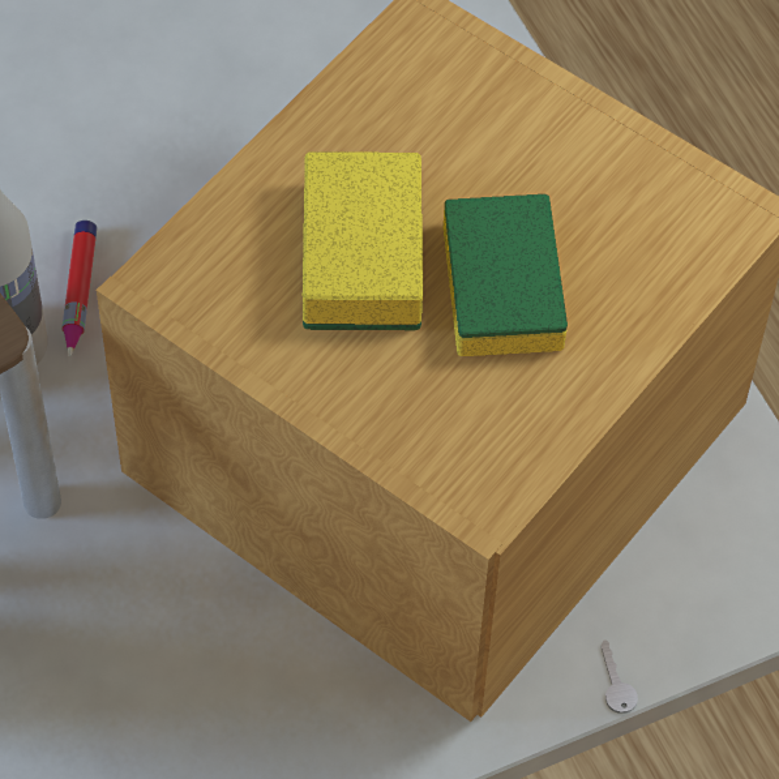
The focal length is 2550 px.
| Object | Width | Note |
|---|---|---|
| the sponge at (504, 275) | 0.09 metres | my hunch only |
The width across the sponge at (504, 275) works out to 0.07 metres.
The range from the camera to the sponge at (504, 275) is 1.59 metres.
